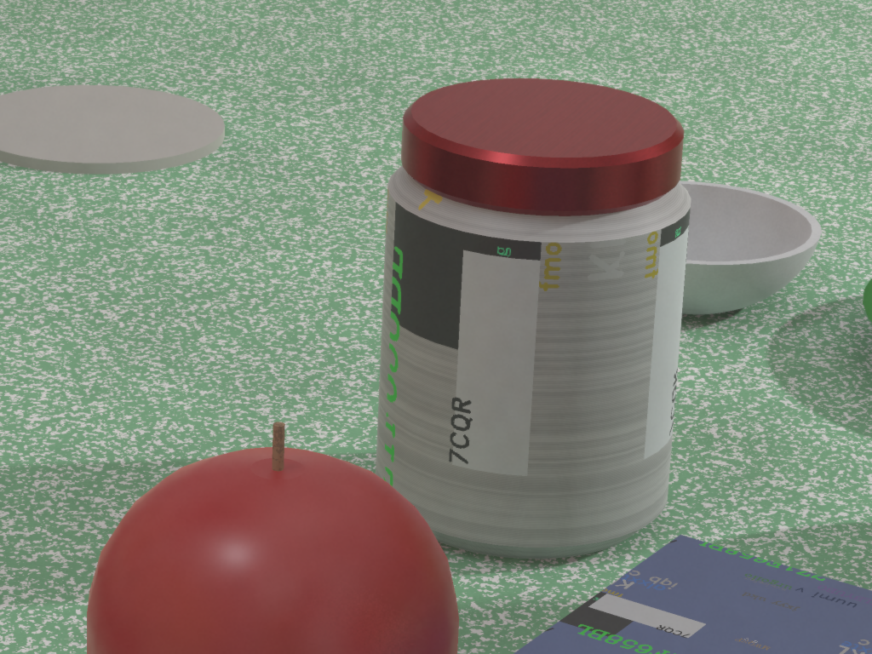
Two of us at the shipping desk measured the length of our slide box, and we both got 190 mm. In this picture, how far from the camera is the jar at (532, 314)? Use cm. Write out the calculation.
True size ≈ 12.5 cm
Opposite edges: (511, 556), (548, 79)
Size in the image = √((548 - 511)² + (556 - 79)²) = 478 px
Focal length ≈ 3120 px
Distance from the camera = focal length · true size / size in the image = 3120 · 12.5 / 478 = 81.6 cm
